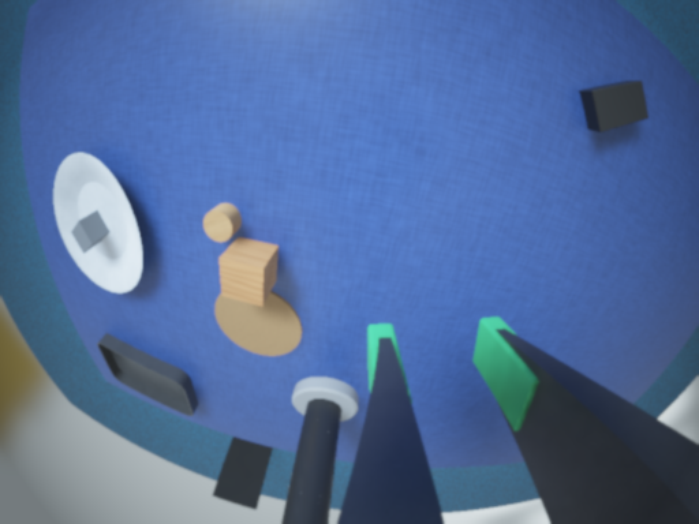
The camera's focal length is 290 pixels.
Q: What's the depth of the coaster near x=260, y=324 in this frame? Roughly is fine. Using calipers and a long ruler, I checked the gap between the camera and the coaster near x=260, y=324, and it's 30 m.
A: That 30 m doesn't fit this picture. I'd estimate 30 cm.
